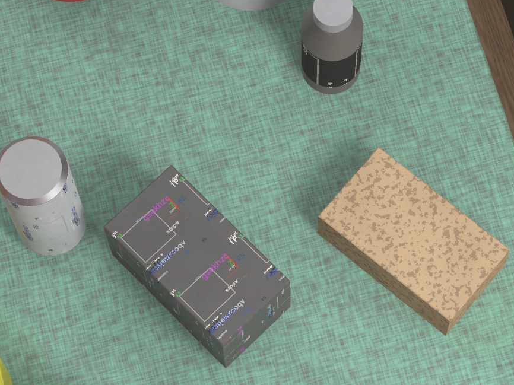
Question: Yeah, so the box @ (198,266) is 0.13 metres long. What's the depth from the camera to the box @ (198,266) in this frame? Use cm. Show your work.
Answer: Actual size = 13.0 cm (from the question)
Edge pixels: (133, 199), (264, 331)
Size in the image = sqrt((264 - 133)^2 + (331 - 199)^2) = 186 px
Focal length ≈ 1940 px
Distance from the camera = focal length * actual size / size in the image = 1940 * 13.0 / 186 = 135.6 cm
